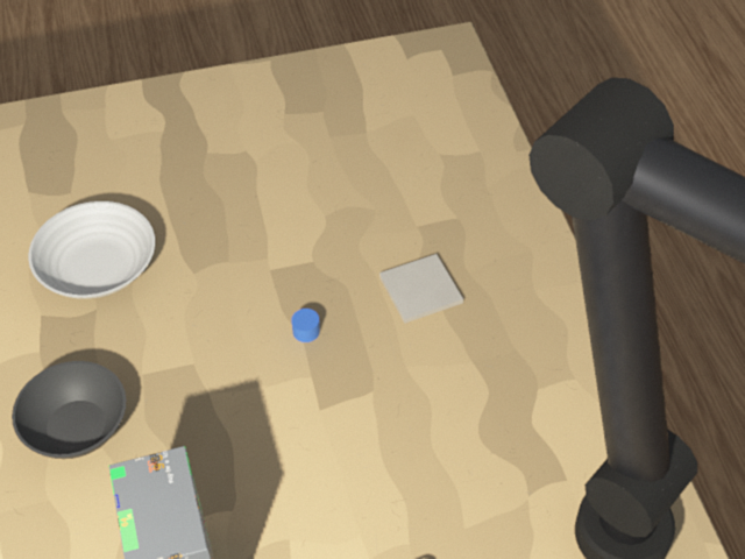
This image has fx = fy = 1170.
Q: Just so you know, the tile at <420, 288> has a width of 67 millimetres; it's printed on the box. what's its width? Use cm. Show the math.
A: Real span ~ 6.7 cm (from the question)
Answer: 6.7 cm
